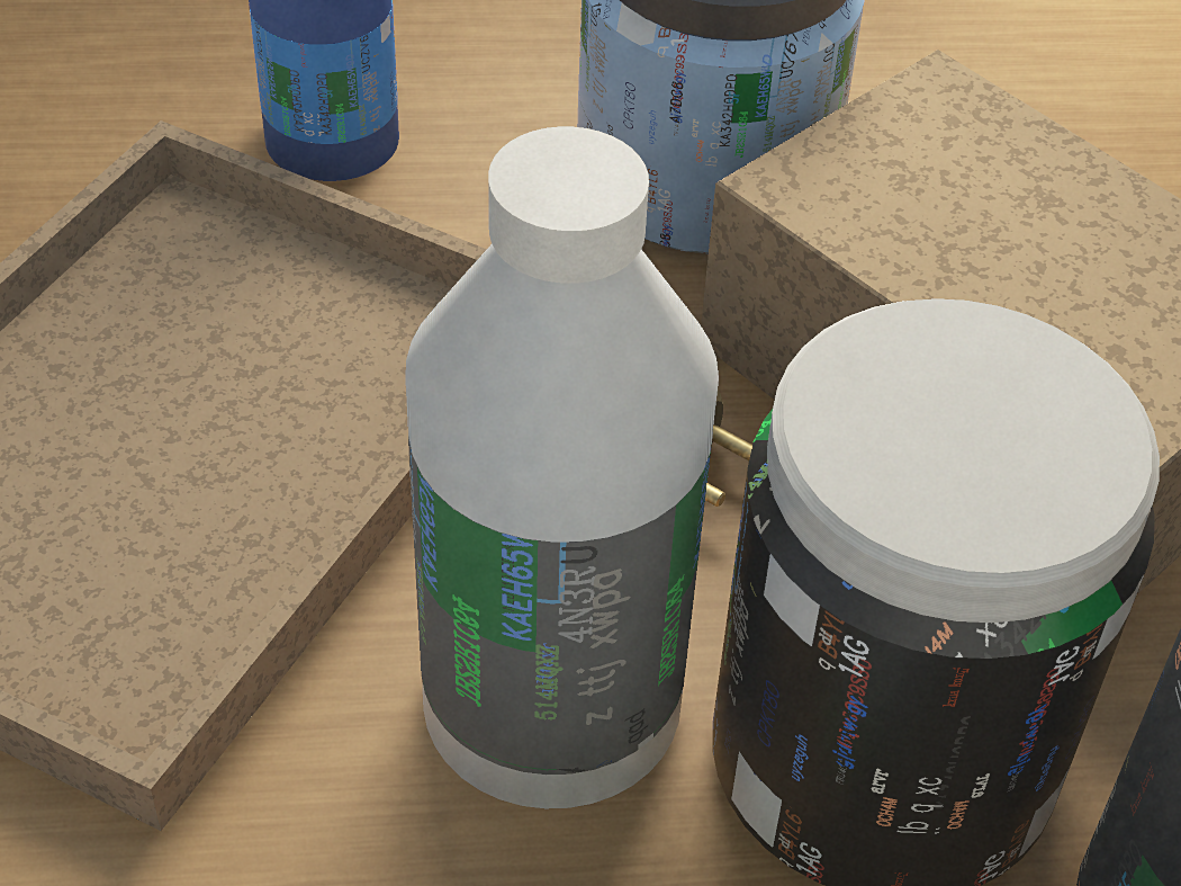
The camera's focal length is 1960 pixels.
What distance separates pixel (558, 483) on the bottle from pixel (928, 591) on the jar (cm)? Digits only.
7.5
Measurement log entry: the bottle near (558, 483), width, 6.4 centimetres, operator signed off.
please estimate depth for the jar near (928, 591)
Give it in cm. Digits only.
38.8
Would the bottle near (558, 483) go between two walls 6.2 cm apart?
Nope
